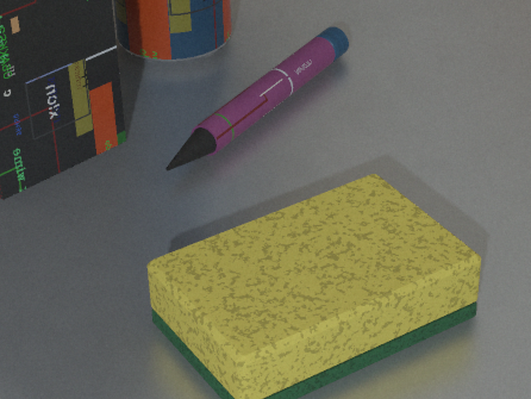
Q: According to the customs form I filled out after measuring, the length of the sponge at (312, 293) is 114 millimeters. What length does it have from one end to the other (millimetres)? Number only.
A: 114
